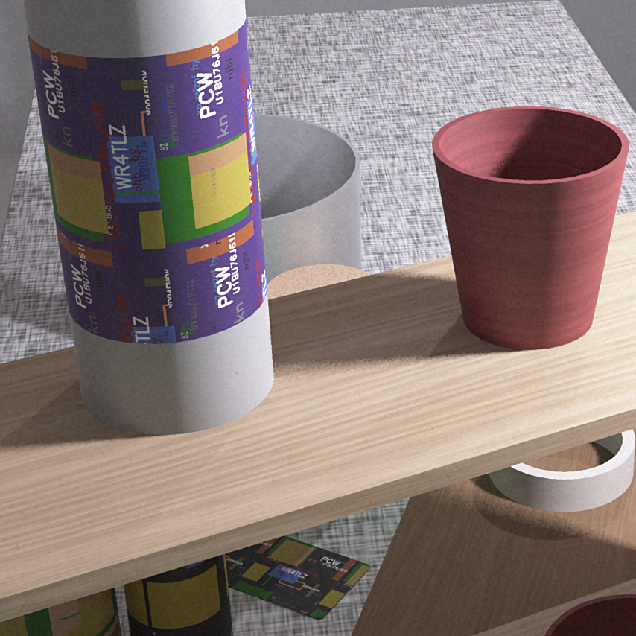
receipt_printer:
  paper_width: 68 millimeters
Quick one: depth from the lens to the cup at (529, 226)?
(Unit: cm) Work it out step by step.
Physical span: about 6.6 cm
Edge pixels: (447, 228), (611, 228)
Span in pixels = 611 - 447 = 164 px
Focal length: about 1580 px
Distance = focal length * physical span / span in pixels = 1580 * 6.6 / 164 = 63.6 cm
